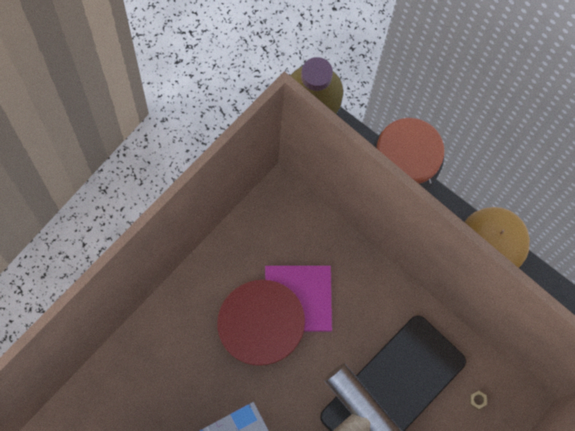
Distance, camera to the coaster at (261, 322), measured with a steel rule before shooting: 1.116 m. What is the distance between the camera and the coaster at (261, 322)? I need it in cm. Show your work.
Depth = 111.6 cm, as given
So the depth is 111.6 cm.
